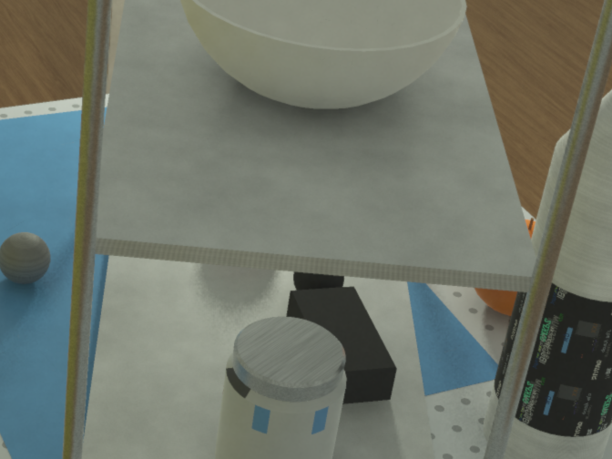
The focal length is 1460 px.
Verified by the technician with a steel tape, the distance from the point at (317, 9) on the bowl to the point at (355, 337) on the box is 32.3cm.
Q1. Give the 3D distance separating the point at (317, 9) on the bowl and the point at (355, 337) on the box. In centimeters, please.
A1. 32.3cm

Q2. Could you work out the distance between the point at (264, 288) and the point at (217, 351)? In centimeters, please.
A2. about 12.1cm

